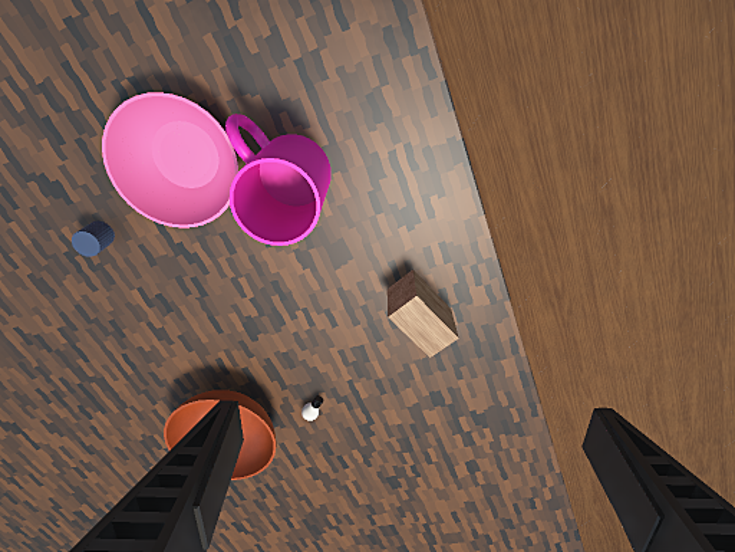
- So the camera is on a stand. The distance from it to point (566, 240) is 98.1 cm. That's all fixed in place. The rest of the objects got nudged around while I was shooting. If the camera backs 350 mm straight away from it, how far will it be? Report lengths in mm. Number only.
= 1331
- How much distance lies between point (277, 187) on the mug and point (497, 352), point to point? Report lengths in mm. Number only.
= 257
